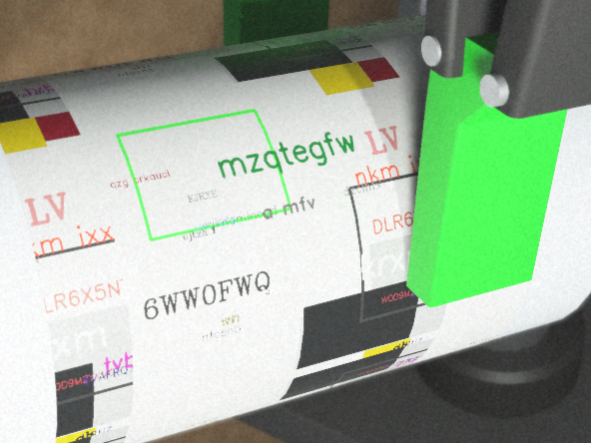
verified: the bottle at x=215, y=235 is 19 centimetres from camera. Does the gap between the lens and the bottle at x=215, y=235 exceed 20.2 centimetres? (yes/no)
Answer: No
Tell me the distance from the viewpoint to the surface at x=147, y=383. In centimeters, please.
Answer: 19.1 centimetres
